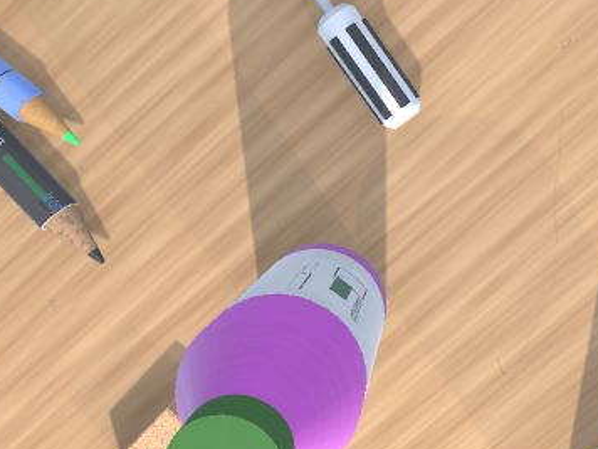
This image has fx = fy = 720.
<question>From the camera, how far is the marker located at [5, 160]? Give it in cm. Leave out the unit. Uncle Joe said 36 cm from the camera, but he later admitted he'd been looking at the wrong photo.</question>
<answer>33.5</answer>
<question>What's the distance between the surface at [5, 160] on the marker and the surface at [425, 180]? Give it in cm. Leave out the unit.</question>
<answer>17.8</answer>
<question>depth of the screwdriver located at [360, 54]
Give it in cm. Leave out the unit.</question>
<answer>29.9</answer>
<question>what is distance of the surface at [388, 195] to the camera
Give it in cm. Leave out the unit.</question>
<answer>32.4</answer>
